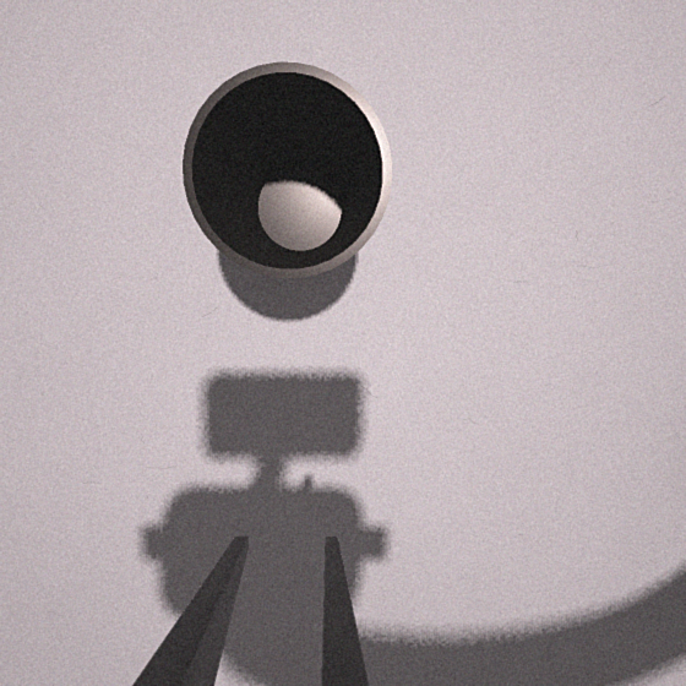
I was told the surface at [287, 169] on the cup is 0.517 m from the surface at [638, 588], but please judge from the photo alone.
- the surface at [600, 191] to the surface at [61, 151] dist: 0.273 m.
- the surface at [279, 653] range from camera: 0.297 m.
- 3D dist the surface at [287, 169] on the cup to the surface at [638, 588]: 0.305 m.
